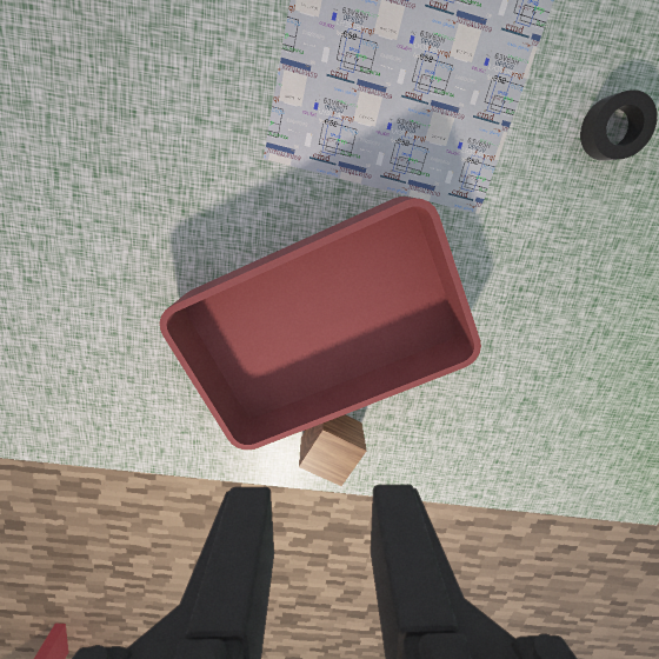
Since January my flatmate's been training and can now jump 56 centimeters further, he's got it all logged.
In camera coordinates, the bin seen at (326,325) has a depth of 41.8 centimeters.
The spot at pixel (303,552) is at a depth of 134.9 centimeters.
